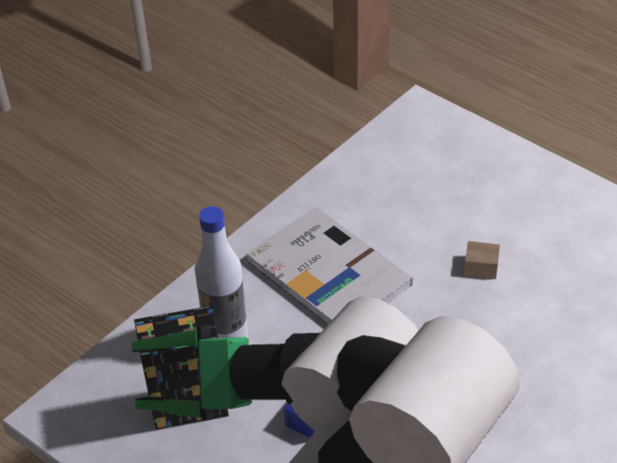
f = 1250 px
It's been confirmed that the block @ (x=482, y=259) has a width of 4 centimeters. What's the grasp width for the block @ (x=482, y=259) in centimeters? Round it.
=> 4 centimeters
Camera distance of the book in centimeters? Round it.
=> 153 centimeters
